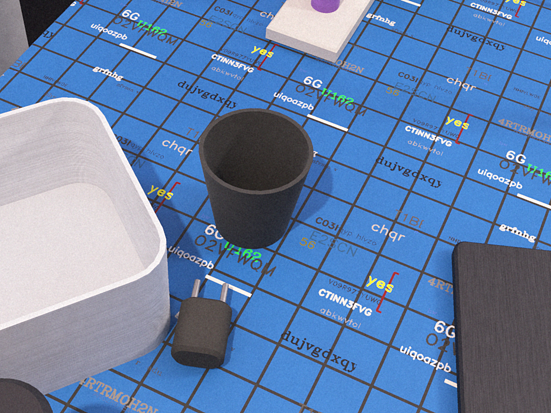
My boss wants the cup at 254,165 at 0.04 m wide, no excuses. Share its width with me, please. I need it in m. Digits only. 0.07
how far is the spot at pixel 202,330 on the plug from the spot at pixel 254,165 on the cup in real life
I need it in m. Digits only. 0.14
